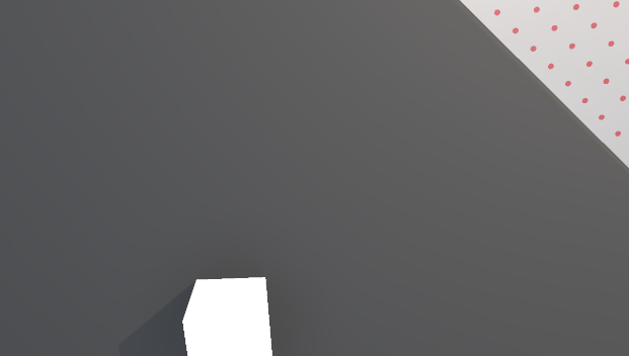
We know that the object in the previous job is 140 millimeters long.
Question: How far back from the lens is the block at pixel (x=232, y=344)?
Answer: Along the camera's viewing axis, the block at pixel (x=232, y=344) is 261 millimeters out.

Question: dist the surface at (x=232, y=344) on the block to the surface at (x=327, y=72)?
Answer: The vector from the surface at (x=232, y=344) on the block to the surface at (x=327, y=72) has a length of 126 millimeters.

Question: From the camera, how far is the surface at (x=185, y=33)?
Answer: Along the camera's viewing axis, the surface at (x=185, y=33) is 249 millimeters out.

